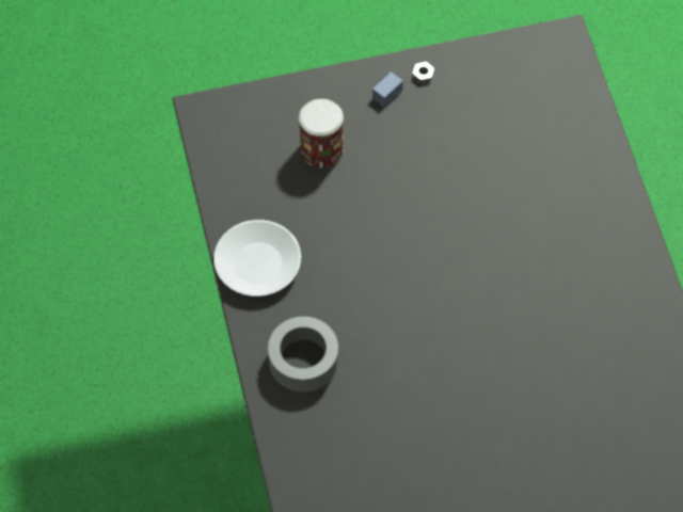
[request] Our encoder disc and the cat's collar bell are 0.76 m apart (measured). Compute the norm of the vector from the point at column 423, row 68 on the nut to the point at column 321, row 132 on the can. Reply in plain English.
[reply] approx 0.29 m
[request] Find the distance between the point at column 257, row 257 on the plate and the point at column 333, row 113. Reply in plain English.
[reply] 0.28 m or so.
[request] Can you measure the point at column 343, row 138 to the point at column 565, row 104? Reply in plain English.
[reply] About 0.4 m, straight-line.
